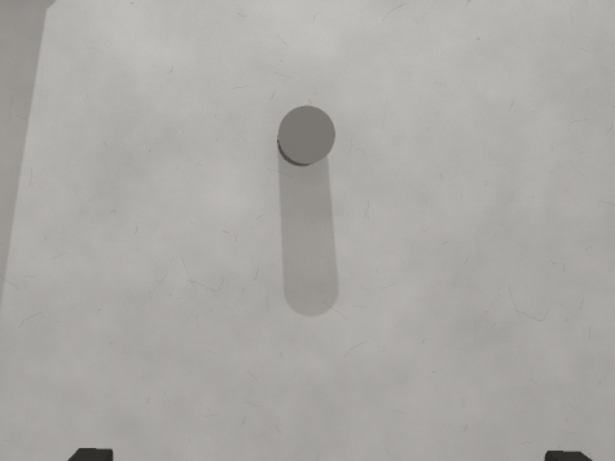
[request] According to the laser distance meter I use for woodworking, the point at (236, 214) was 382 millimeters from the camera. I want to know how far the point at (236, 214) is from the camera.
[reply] 382 millimeters
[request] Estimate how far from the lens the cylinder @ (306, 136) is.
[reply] 327 millimeters
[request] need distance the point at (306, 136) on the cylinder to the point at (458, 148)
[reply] 115 millimeters
